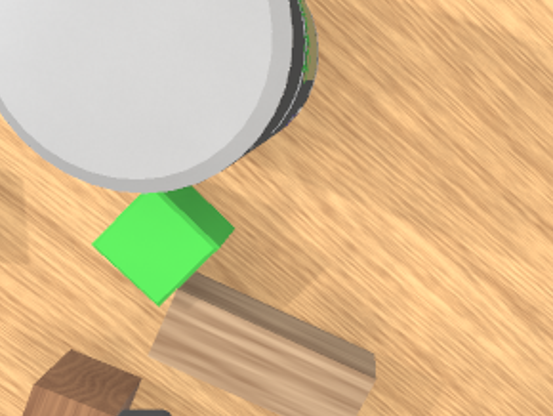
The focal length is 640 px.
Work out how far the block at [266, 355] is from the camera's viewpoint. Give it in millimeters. 253
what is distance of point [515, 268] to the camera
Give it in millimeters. 258
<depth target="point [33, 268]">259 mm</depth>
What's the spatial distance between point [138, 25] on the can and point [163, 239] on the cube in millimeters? 95
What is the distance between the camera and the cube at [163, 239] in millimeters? 218
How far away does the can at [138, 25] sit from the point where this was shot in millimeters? 135
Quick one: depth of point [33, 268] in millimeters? 259
